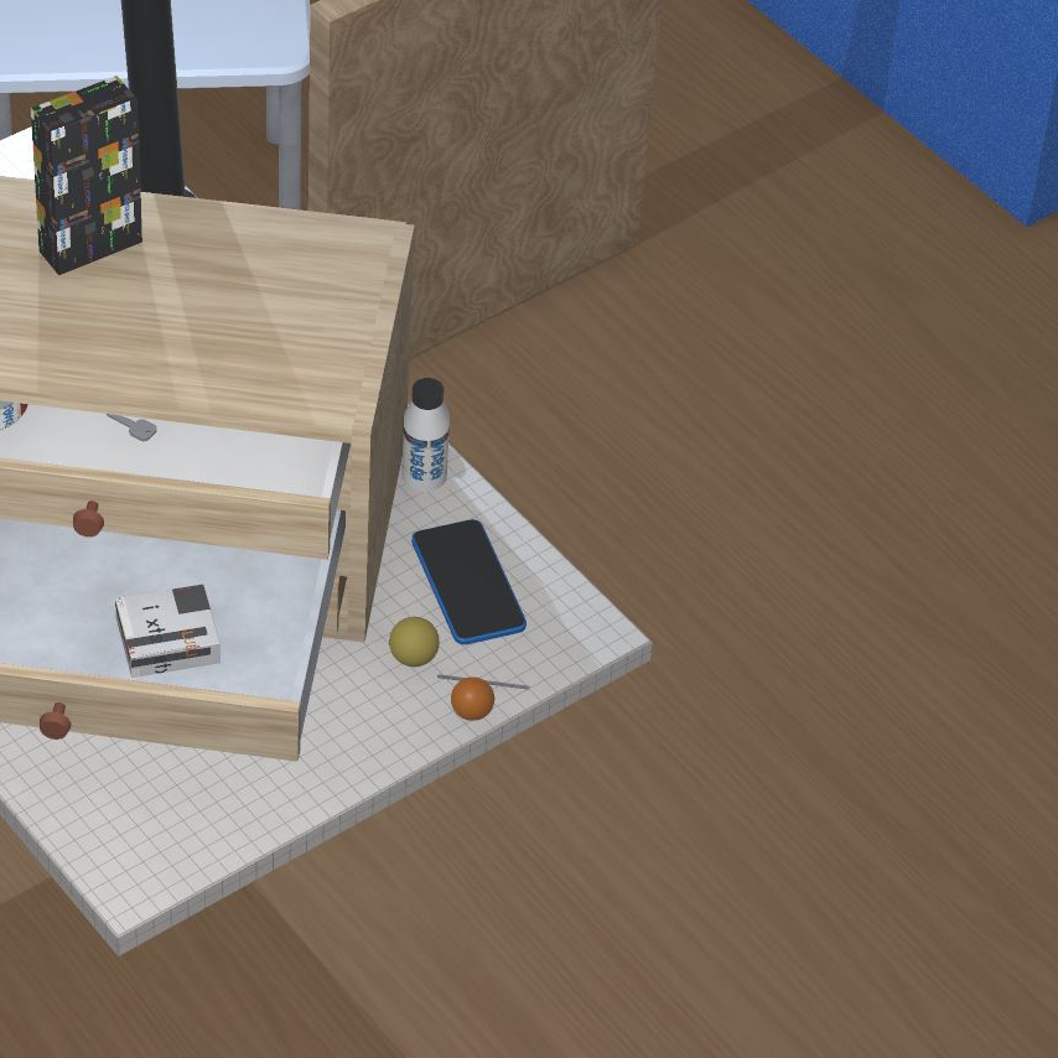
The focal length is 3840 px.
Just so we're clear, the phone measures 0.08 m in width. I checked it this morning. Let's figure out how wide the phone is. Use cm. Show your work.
True size = 8.0 cm (given)
No estimate is needed, so the answer is 8.0 cm.
